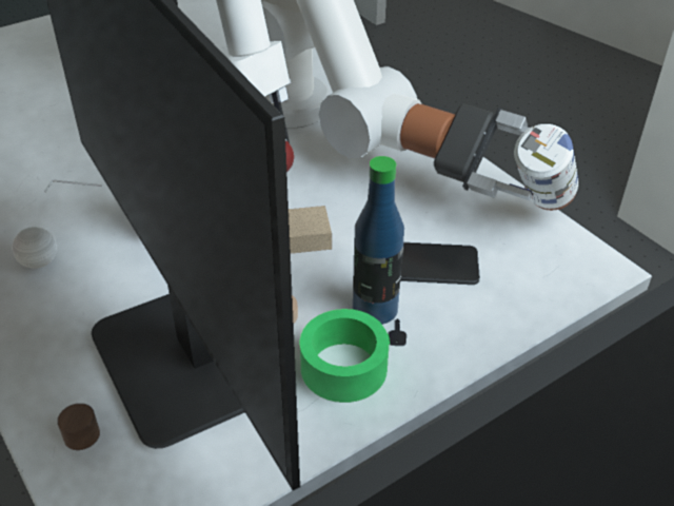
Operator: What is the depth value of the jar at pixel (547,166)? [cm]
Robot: 103
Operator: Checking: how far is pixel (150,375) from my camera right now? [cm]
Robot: 97.1
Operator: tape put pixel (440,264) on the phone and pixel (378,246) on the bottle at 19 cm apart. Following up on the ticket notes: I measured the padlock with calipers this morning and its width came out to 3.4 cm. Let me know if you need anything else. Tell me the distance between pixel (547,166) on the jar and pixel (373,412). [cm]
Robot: 37.7
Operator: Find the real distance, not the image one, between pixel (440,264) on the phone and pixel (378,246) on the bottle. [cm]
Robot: 19
